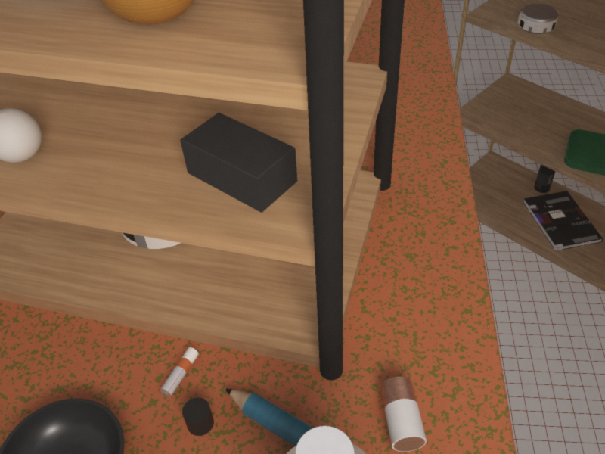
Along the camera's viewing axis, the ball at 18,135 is 48.2 centimeters out.
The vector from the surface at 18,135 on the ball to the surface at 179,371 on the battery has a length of 22.6 centimeters.
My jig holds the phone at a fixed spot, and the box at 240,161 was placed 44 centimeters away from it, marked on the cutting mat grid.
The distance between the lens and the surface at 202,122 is 53.1 centimeters.
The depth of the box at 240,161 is 44 centimeters.
